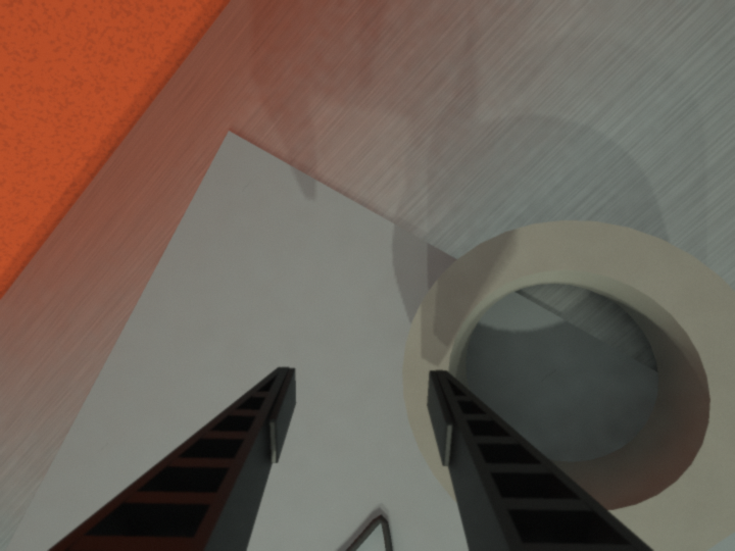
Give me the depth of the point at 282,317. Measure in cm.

Looks like 22.7 cm.

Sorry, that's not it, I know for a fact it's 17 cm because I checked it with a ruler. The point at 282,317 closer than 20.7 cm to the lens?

Yep

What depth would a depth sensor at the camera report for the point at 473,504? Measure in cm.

6.2 cm.

